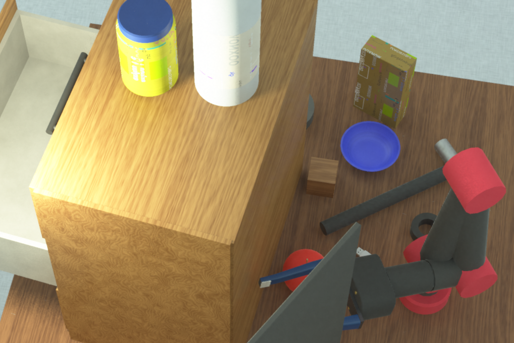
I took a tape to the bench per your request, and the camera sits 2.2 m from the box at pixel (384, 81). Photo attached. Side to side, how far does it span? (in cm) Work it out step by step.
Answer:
Depth: about 220.0 cm (as stated)
Edge pixels: (357, 76), (410, 87)
Apparent span = sqrt((410 - 357)^2 + (87 - 76)^2) = 54 px
Focal length: about 1280 px
Real span = depth * apparent span / focal length = 220.0 * 54 / 1280 = 9.3 cm
